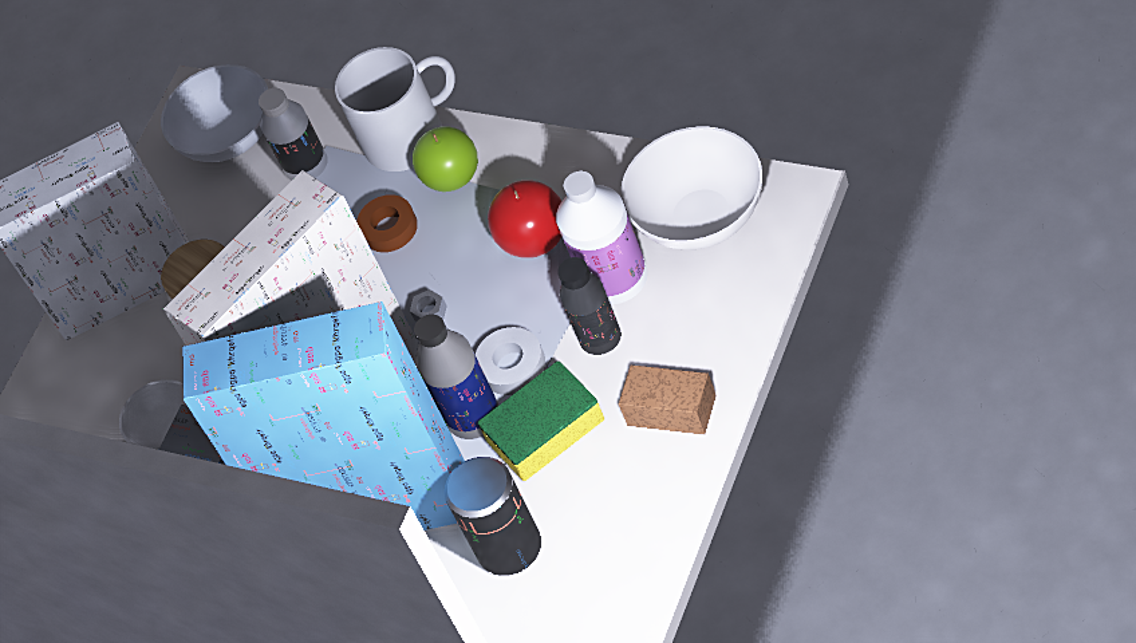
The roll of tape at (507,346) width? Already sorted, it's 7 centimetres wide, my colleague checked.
7 centimetres
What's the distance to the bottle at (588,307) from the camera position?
300 centimetres
